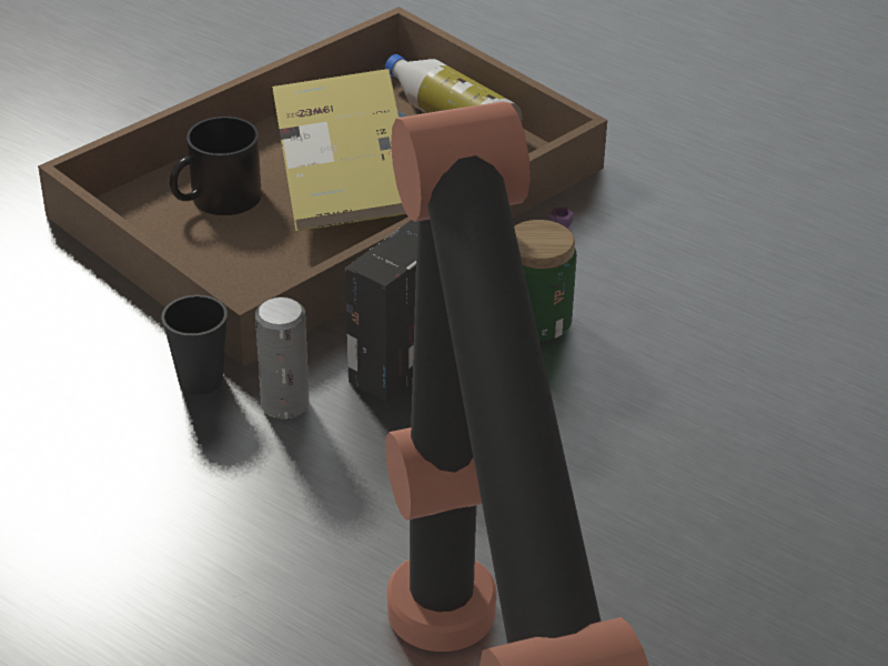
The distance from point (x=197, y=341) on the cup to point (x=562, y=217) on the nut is 0.6 m.
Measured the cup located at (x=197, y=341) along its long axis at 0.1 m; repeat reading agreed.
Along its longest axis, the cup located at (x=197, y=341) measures 0.1 m.
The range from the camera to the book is 2.1 m.
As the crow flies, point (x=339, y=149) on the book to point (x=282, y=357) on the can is 0.4 m.
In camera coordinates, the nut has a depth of 2.1 m.
